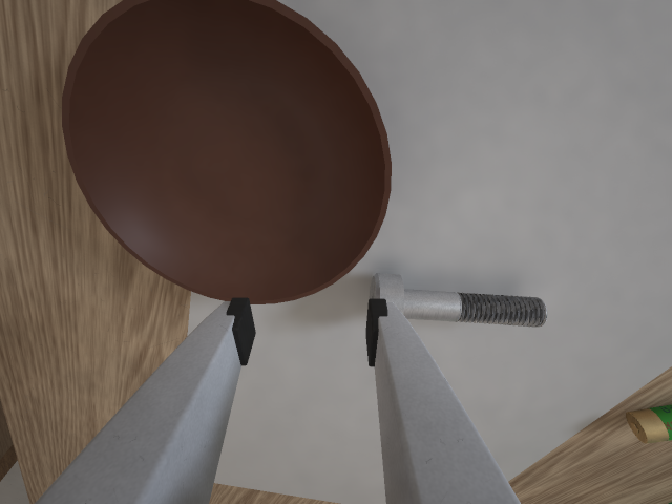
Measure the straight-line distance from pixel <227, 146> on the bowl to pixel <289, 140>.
1.3 inches.
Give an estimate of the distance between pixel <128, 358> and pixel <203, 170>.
7.9 inches.
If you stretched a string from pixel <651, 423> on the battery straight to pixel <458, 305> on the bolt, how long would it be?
9.7 inches.
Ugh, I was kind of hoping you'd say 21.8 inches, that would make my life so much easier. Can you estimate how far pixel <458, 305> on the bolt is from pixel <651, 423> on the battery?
9.7 inches.
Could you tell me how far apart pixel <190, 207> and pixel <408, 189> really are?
5.1 inches.
